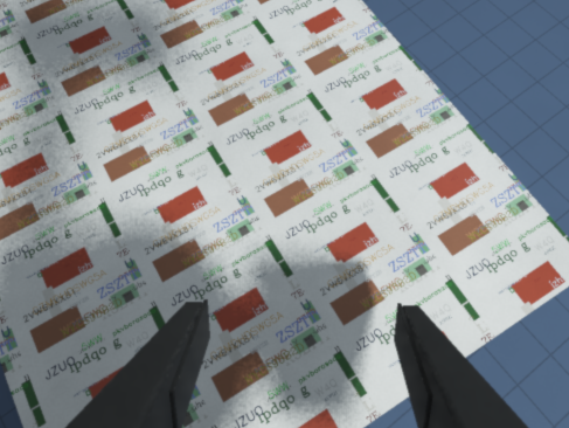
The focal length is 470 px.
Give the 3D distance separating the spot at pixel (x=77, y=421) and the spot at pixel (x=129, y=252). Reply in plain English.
I get 10.4 cm.
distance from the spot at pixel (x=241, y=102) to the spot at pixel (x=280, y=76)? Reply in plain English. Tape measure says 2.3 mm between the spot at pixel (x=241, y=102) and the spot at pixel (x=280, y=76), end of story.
That 2.3 mm doesn't fit this picture. I'd estimate 2.3 cm.
